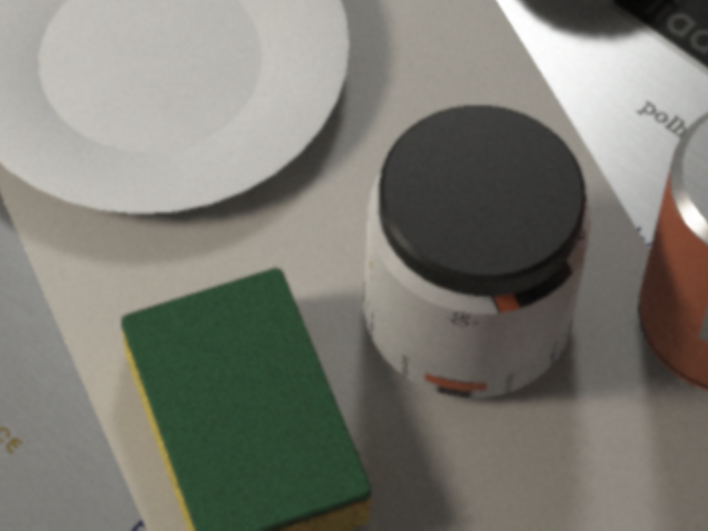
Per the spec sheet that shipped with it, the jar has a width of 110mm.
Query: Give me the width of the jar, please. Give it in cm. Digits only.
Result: 11
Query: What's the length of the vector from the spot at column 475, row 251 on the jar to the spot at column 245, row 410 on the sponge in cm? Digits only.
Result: 15.2
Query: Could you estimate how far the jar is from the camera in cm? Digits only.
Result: 119.5
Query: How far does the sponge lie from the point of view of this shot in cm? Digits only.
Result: 124.2
